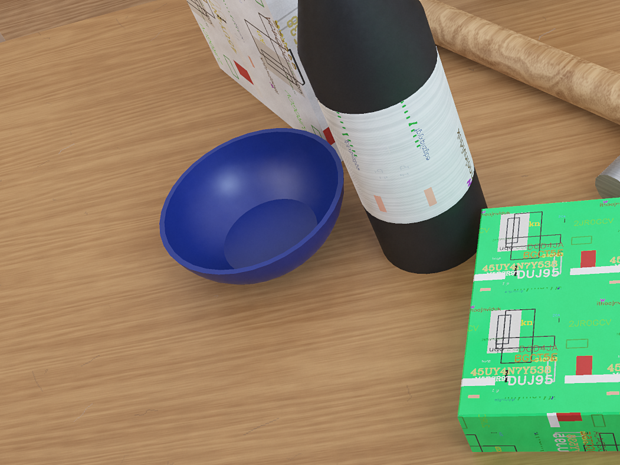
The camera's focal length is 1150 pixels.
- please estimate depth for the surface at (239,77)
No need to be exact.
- Approximately 0.74 m
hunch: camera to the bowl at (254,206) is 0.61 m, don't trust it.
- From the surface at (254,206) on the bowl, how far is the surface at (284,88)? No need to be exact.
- Approximately 0.07 m
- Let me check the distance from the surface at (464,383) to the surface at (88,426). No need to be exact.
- Approximately 0.21 m
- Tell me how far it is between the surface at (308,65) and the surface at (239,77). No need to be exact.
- Approximately 0.24 m
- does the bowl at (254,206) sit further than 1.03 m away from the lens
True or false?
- False
